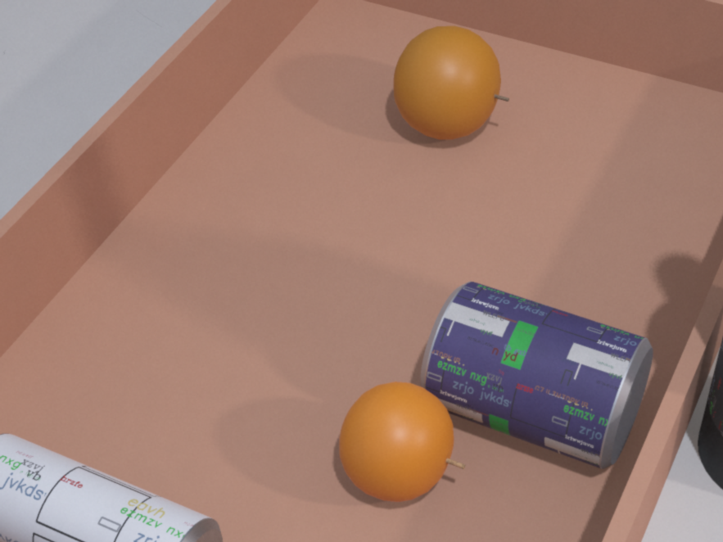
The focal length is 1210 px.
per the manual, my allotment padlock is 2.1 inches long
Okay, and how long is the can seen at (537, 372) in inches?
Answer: 4.7 inches
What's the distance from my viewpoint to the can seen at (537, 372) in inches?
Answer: 24.6 inches
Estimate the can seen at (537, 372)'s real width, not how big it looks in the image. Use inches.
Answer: 2.8 inches
